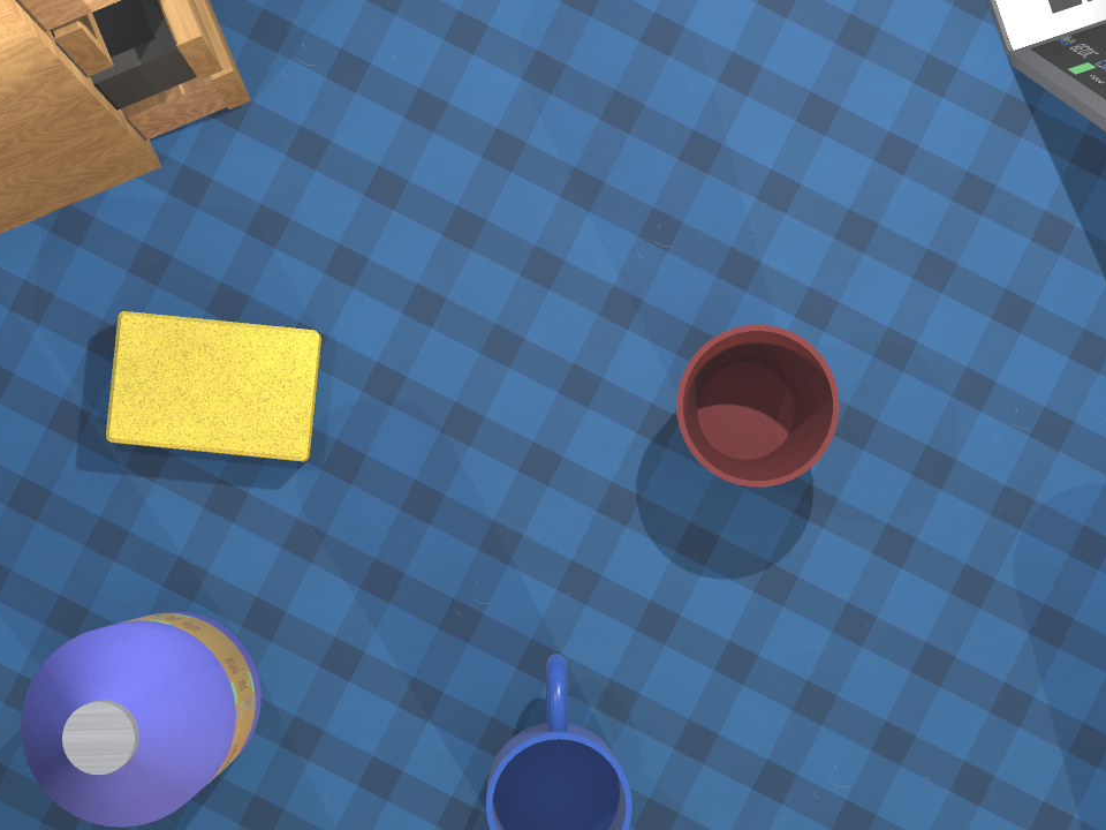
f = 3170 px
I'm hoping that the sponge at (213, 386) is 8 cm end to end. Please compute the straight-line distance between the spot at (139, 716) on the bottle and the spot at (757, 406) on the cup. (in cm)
42 cm
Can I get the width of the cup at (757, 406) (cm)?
8 cm
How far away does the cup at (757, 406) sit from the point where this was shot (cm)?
162 cm
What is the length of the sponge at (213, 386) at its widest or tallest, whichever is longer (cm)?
10 cm
